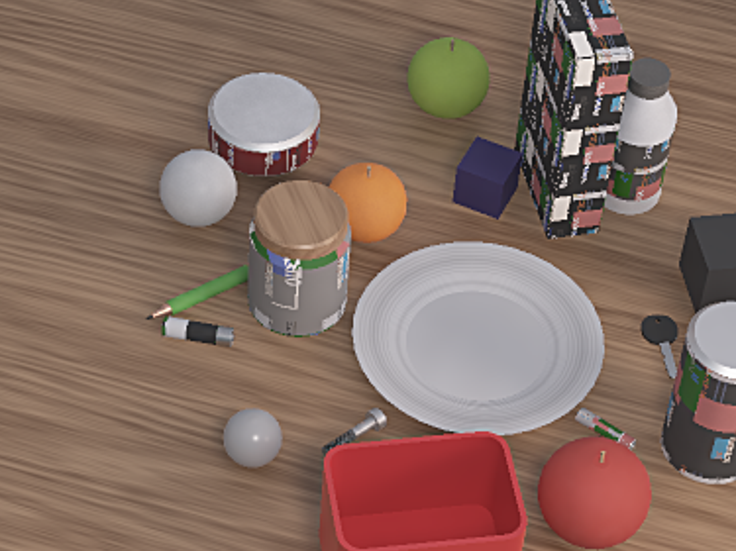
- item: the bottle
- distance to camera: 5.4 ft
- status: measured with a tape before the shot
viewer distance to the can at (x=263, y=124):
5.6 ft
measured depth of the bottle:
5.4 ft
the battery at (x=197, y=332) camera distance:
5.2 ft
